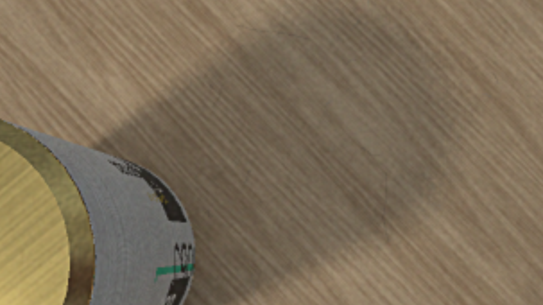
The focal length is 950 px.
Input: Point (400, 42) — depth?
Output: 31.6 cm
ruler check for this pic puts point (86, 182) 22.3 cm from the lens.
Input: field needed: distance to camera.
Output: 22.3 cm
